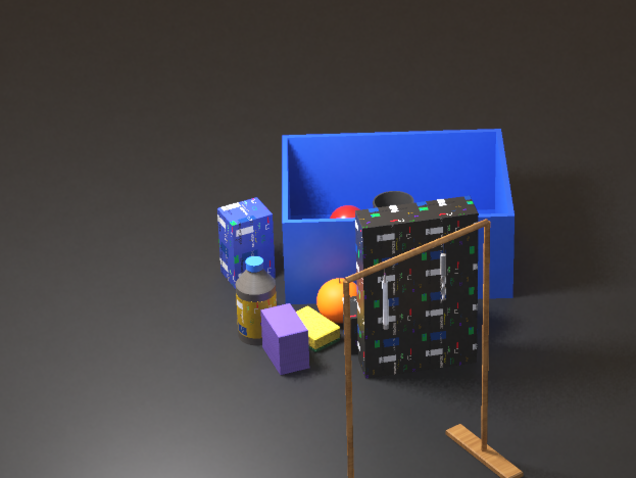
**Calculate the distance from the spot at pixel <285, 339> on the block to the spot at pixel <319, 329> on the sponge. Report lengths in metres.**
0.11

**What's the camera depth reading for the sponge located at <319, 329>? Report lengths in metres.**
4.09

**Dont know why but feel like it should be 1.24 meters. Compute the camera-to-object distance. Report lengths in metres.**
4.09

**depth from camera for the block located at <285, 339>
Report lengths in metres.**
4

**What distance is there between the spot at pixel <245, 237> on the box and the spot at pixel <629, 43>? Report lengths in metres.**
1.18

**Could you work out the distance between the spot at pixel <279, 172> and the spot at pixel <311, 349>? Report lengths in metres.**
0.6

